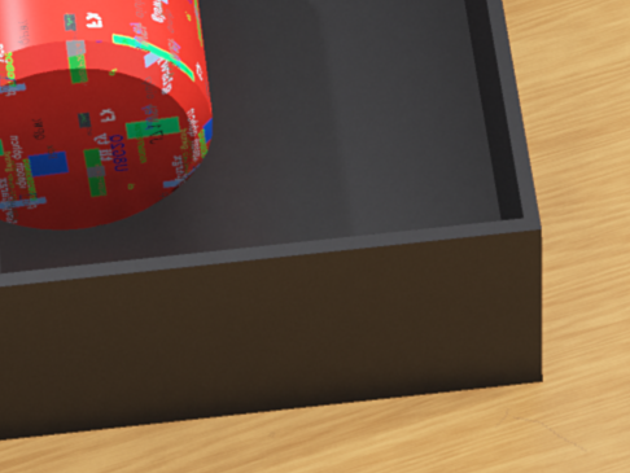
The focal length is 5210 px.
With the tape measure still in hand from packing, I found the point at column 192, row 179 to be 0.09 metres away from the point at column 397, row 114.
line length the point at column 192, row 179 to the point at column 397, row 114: 0.09 metres
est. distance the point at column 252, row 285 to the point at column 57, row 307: 0.07 metres
